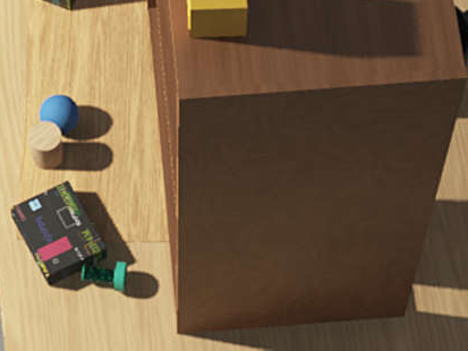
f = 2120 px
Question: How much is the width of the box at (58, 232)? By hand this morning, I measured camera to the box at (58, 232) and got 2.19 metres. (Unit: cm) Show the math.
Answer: Distance ≈ 219.0 cm (given)
Opposite edges: (28, 249), (87, 217)
Size in the image = sqrt((87 - 28)^2 + (249 - 217)^2) = 67 px
Real size = distance * size in the image / focal length = 219.0 * 67 / 2120 = 6.9 cm
